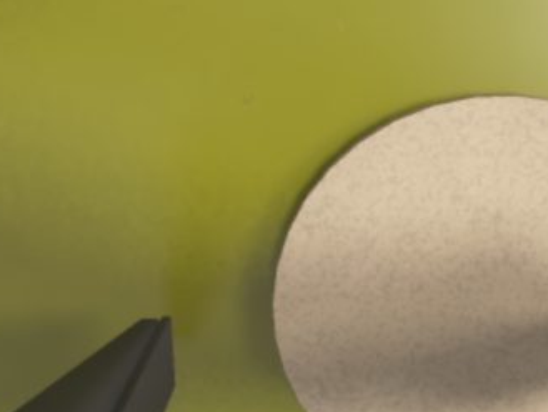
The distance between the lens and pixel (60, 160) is 7.3 in.
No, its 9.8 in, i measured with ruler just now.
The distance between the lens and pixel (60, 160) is 9.8 in.
